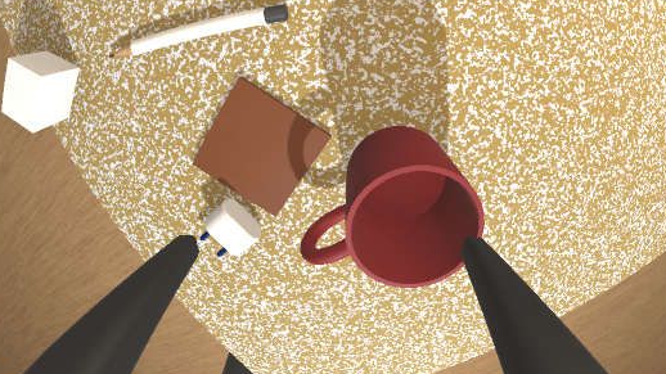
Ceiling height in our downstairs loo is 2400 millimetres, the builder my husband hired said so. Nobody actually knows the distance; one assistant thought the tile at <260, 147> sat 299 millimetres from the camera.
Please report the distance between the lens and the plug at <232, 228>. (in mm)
248
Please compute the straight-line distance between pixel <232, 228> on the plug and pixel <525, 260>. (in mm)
248
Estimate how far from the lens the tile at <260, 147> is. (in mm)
243
